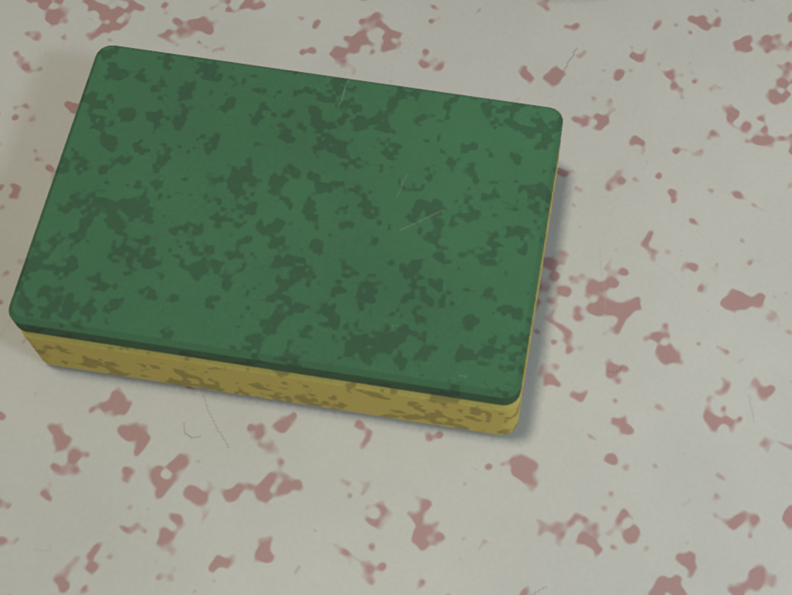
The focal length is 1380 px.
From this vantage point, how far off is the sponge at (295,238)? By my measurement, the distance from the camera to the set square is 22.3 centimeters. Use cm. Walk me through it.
Actual size ≈ 9.8 cm
Endpoints: (47, 196), (541, 273)
Size in the image = √((541 - 47)² + (273 - 196)²) = 500 px
Depth = focal length · actual size / size in the image = 1380 · 9.8 / 500 = 27.0 cm
